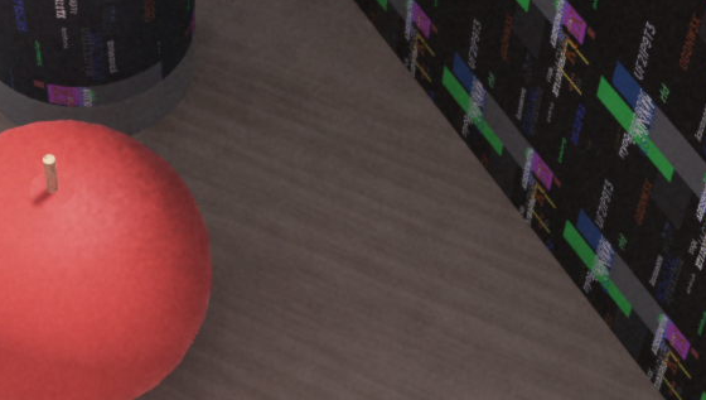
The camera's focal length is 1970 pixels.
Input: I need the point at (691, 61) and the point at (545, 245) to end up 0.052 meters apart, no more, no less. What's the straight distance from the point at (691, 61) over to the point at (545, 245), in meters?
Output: approximately 0.103 meters
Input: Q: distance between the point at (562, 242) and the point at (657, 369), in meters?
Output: approximately 0.039 meters
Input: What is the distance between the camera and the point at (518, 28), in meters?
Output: approximately 0.444 meters
